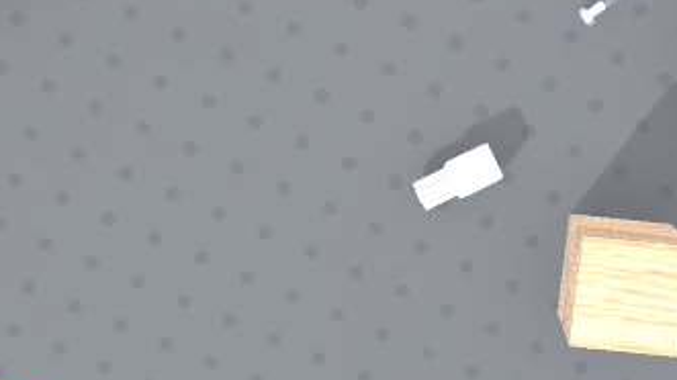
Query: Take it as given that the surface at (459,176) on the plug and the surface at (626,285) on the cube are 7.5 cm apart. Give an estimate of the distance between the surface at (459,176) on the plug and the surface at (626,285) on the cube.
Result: I get 7.5 cm.
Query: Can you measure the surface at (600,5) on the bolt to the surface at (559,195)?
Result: It comes to 7.6 cm.
